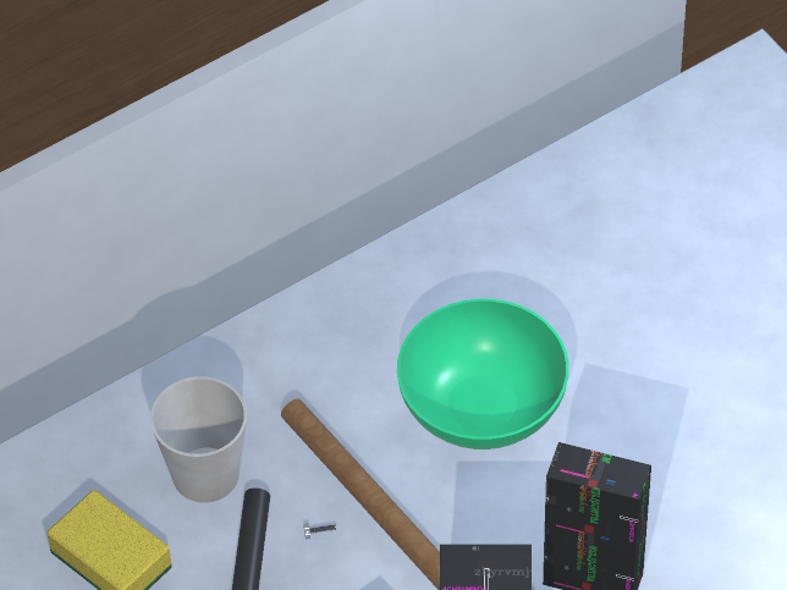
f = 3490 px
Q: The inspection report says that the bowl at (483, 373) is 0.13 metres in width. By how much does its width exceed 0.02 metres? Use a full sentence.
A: That comes to 0.11 metres.
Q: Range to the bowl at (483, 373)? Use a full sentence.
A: In camera coordinates, the bowl at (483, 373) has a depth of 2.7 metres.
